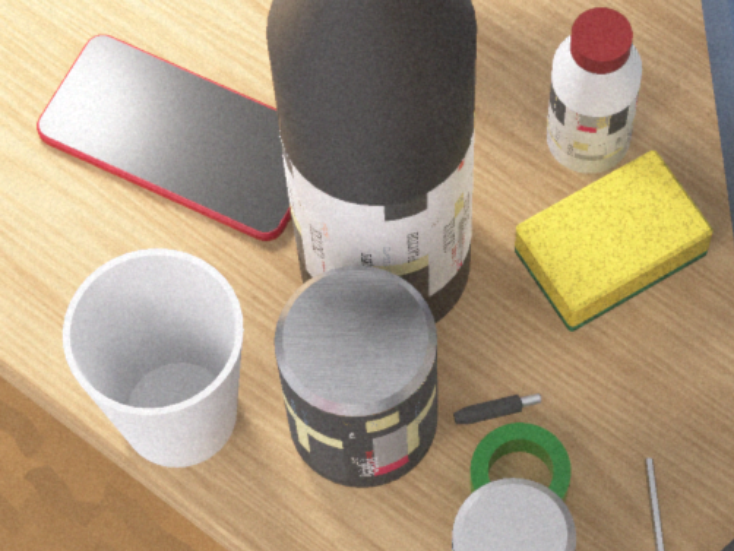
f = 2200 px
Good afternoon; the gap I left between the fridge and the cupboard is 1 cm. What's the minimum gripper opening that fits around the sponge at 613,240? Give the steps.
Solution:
Distance from the camera ≈ 111.5 cm
Edge pixels: (584, 188), (642, 291)
Size in the image = sqrt((642 - 584)^2 + (291 - 188)^2) = 118 px
Real size = distance from the camera * size in the image / focal length = 111.5 * 118 / 2200 = 6.0 cm
